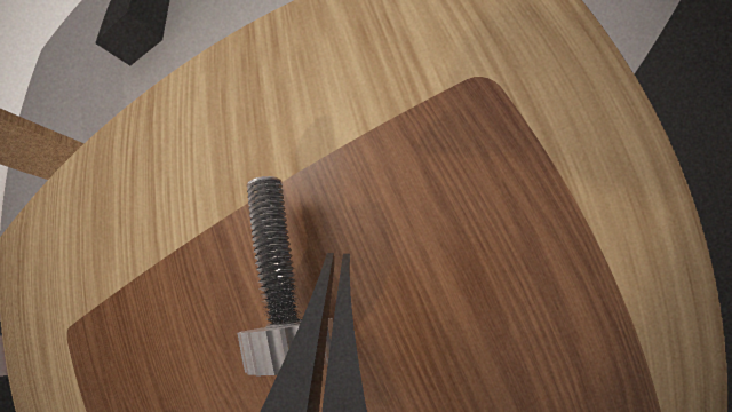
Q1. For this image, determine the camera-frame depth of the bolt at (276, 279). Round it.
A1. ~13cm

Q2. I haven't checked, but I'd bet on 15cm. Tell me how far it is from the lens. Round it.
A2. ~13cm

